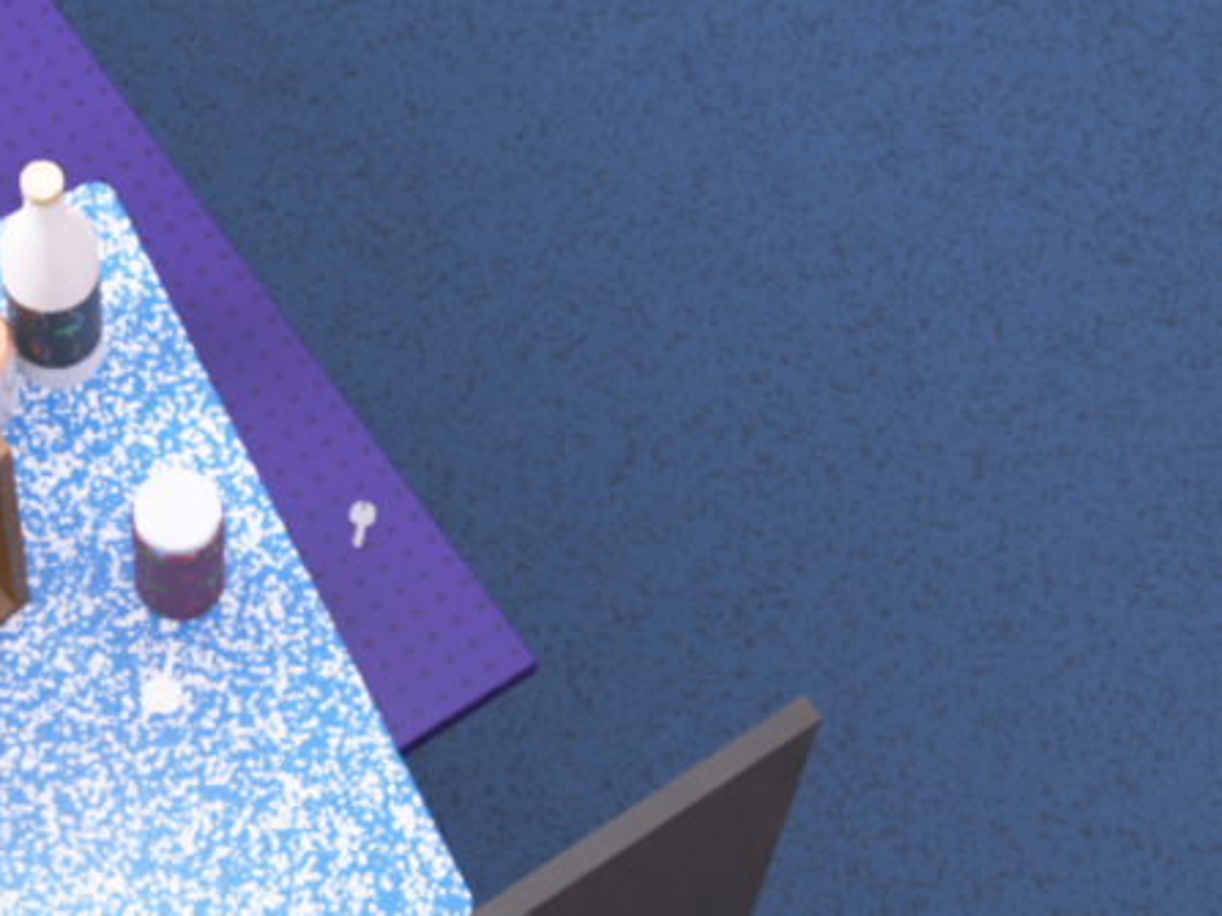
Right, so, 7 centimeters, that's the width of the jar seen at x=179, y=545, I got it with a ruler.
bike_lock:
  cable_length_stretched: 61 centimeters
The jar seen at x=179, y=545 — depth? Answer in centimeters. 337 centimeters
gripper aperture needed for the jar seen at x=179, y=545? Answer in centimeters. 7 centimeters
